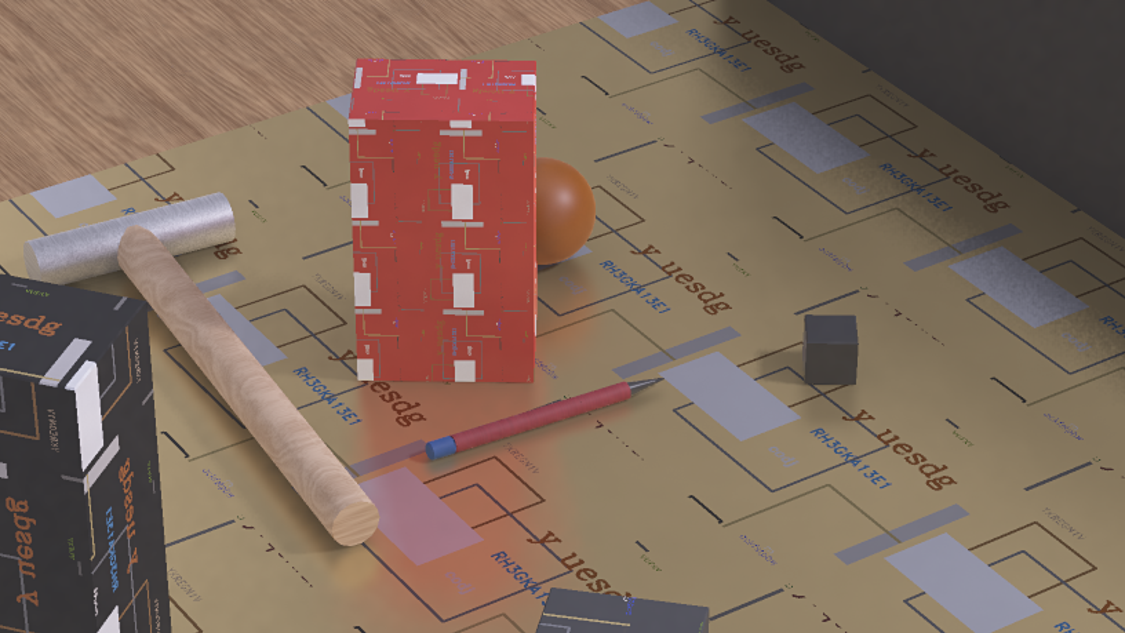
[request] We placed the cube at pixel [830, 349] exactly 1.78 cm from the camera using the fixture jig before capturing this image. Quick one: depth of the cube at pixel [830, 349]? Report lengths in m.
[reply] I think there's been a mix-up: it looks like 1.78 m, not 1.78 cm.
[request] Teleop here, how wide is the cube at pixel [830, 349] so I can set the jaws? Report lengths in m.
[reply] 0.03 m
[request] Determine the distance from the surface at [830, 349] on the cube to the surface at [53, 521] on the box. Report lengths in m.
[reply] 0.47 m
